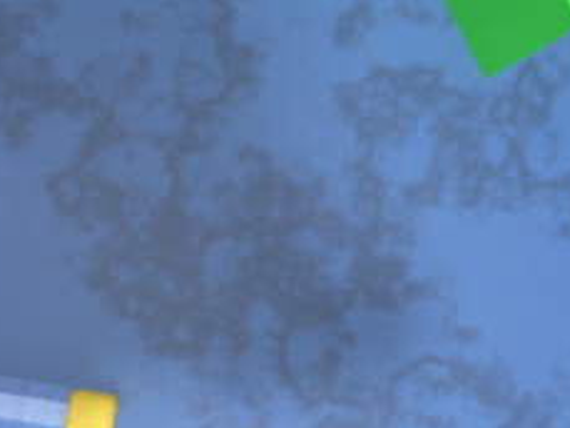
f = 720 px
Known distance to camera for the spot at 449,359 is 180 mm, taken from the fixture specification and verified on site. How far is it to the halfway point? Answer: 90 mm
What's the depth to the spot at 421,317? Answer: roughly 179 mm
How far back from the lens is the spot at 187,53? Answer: roughly 174 mm
